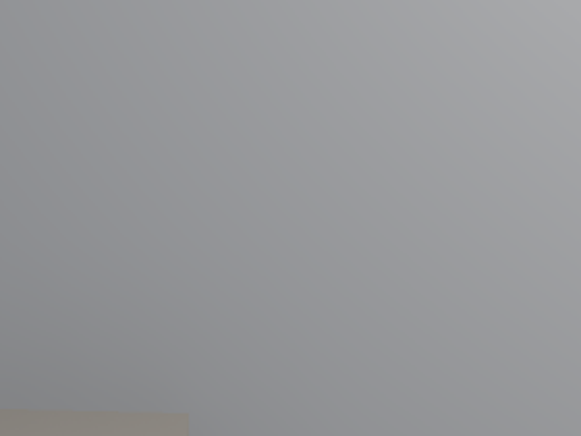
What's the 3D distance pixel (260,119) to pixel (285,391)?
approx. 5.9 cm

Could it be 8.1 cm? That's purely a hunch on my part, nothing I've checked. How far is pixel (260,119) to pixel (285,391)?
approx. 5.9 cm

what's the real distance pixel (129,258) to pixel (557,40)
approx. 9.3 cm

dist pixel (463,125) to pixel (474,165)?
approx. 0.8 cm

